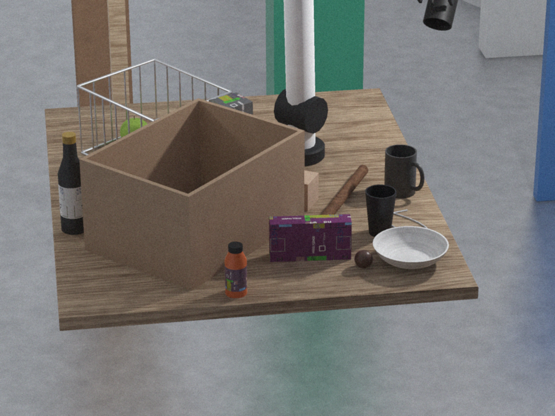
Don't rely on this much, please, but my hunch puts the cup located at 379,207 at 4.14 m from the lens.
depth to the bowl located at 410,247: 3.85 m
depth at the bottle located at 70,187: 3.86 m
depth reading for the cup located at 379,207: 3.86 m
